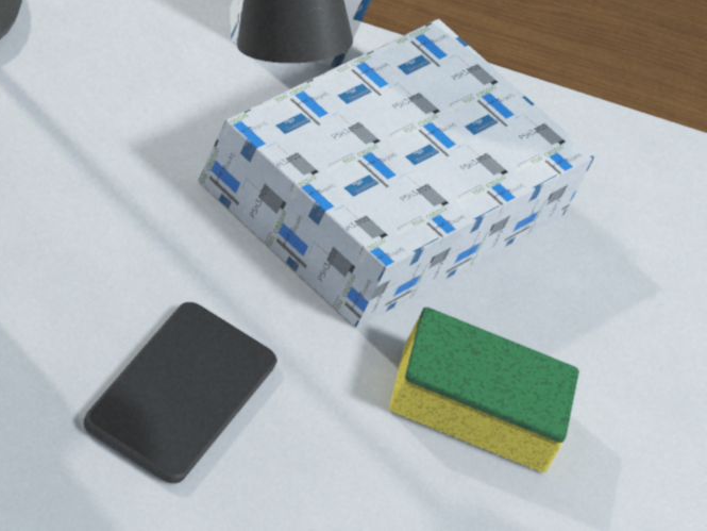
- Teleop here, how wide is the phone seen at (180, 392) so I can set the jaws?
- I'd say 7 cm.
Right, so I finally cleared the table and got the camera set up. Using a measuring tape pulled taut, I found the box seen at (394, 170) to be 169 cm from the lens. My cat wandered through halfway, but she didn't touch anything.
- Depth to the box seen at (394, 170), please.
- The stated value is 169 cm.
